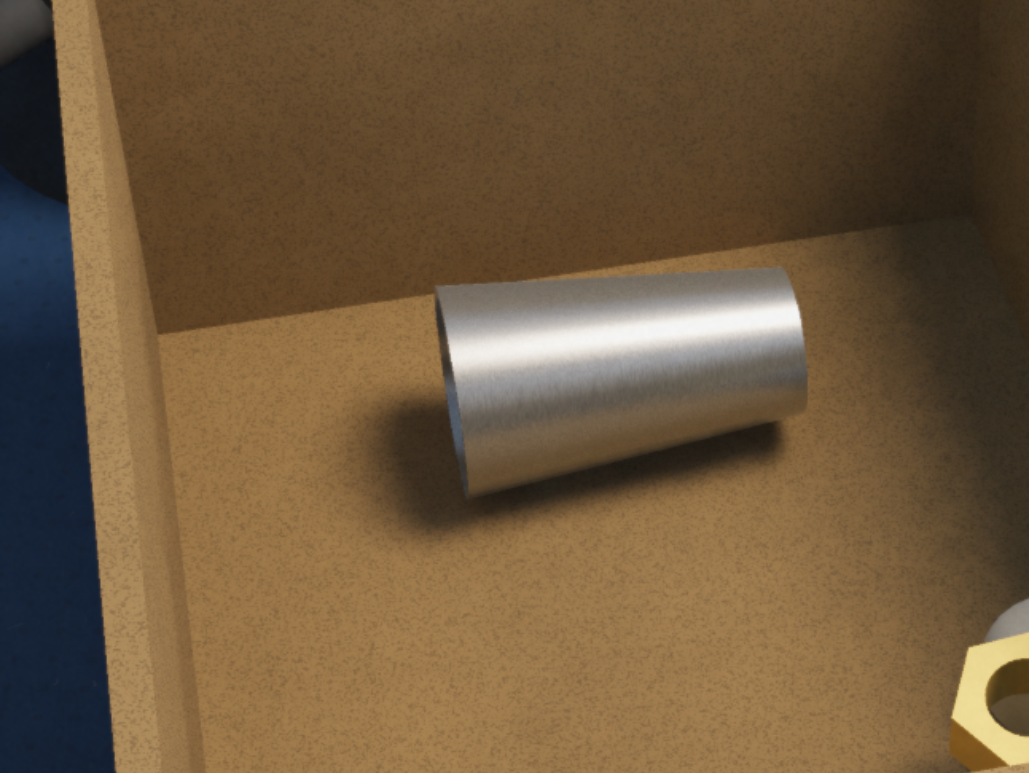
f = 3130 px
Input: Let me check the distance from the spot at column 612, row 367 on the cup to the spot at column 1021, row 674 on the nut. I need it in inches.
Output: 6.6
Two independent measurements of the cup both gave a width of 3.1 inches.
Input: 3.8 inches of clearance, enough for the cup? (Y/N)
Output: Y
